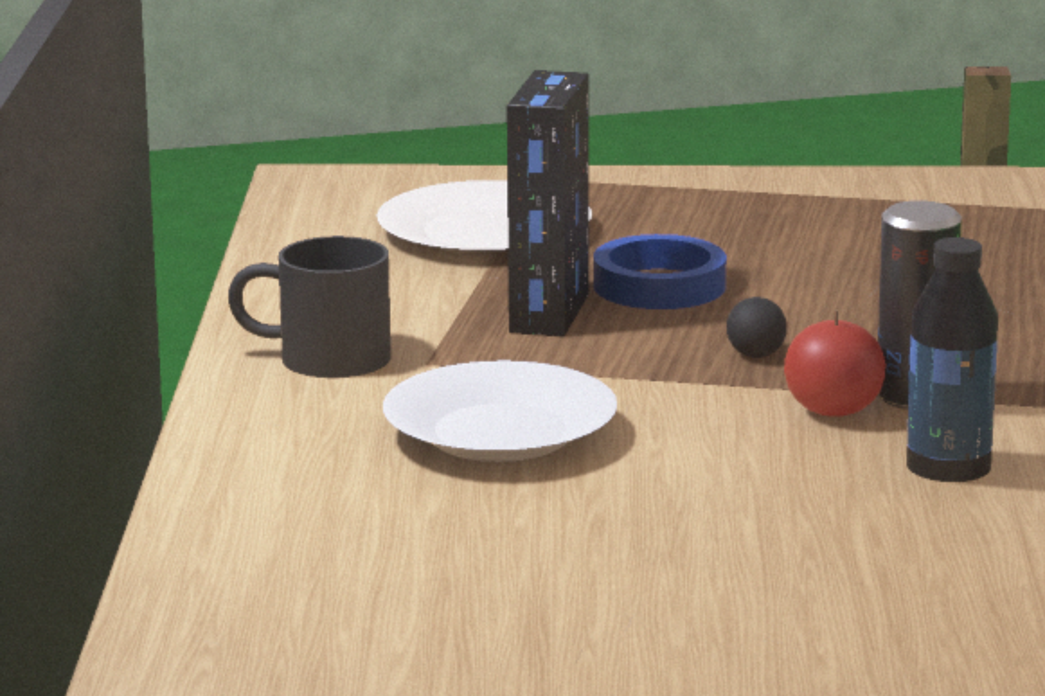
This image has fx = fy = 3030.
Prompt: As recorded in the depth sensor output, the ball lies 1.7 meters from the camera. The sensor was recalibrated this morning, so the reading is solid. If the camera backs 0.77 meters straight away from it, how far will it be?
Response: 2.47 meters

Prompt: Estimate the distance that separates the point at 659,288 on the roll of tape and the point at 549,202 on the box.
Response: 0.1 meters

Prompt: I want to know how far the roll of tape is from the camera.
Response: 1.79 meters

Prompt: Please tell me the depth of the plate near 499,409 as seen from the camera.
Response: 1.64 meters

